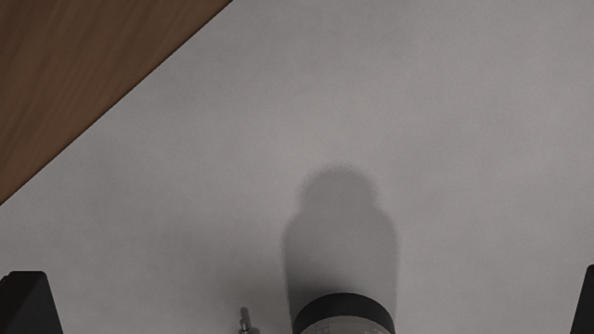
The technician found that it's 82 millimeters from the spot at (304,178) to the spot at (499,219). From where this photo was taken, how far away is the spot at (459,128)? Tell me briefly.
That's 215 millimeters.
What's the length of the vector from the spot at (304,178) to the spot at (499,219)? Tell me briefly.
I get 82 millimeters.
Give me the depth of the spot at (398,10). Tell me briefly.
195 millimeters.
